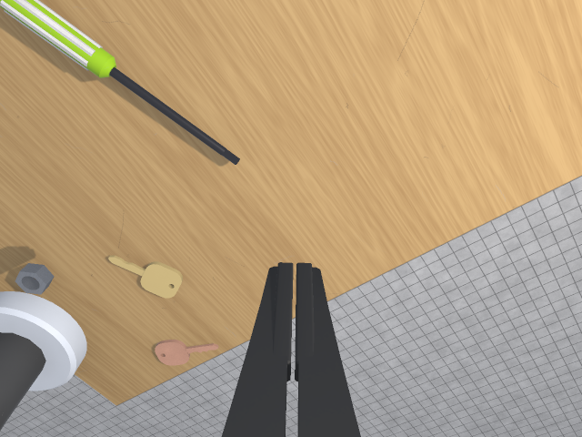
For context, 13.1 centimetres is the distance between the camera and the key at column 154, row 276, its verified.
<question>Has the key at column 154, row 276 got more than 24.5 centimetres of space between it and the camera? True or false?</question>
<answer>false</answer>
